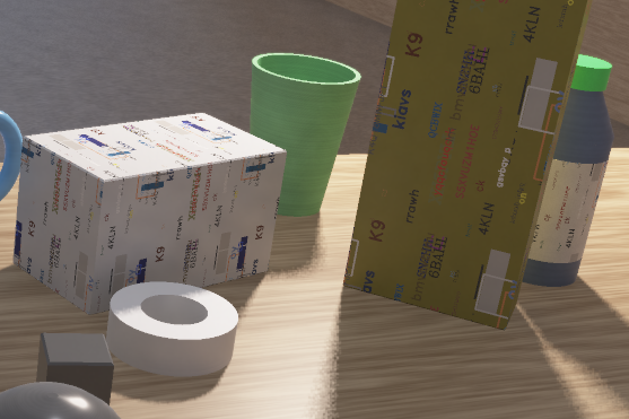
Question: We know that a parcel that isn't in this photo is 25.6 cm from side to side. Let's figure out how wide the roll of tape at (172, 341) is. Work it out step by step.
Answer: Depth ≈ 58.5 cm
Endpoints: (108, 320), (234, 338)
Size in pixels = √((234 - 108)² + (338 - 320)²) = 127 px
Focal length ≈ 1270 px
Actual size = depth · size in pixels / focal length = 58.5 · 127 / 1270 = 5.8 cm
